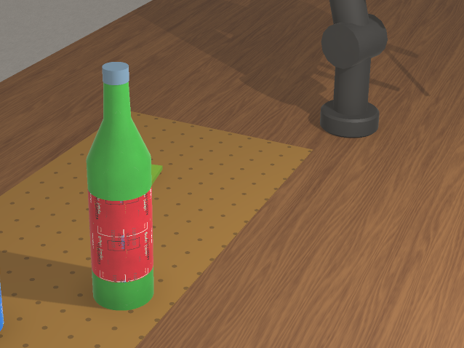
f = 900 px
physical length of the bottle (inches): 12.1
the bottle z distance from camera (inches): 40.6
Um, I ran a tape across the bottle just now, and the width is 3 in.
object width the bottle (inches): 3
